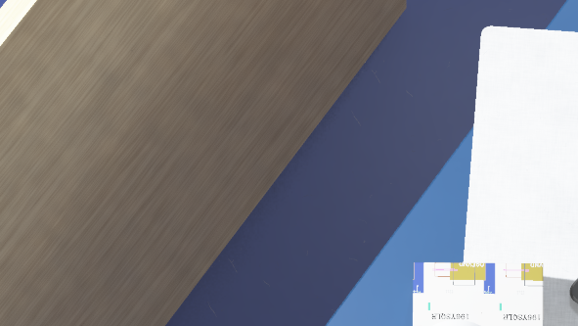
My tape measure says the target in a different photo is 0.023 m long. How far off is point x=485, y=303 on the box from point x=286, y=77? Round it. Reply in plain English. Between point x=485, y=303 on the box and point x=286, y=77, the distance is 0.7 m.
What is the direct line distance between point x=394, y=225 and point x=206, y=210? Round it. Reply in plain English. The segment joining point x=394, y=225 and point x=206, y=210 has a length of 0.3 m.
